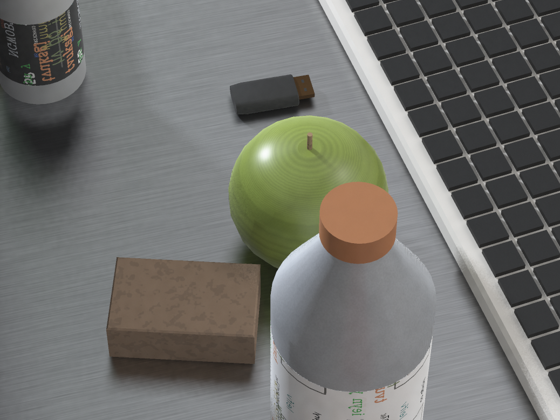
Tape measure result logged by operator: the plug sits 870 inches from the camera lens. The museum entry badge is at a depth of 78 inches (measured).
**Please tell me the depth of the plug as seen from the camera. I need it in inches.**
Roughly 38.7 inches. The 870 inches figure must have the wrong number or unit.

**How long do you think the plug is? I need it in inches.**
1.7 inches

